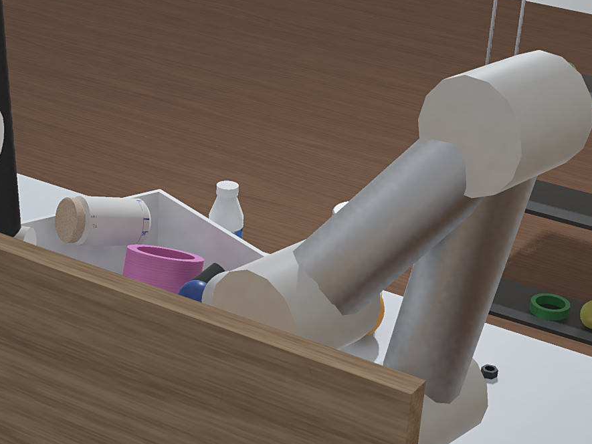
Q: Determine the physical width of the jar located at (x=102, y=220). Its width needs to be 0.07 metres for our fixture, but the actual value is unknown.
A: 0.06 metres
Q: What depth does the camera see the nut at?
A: 1.73 metres
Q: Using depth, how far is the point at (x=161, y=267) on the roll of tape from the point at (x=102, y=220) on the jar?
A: 0.13 metres
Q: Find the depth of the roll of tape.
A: 1.7 metres
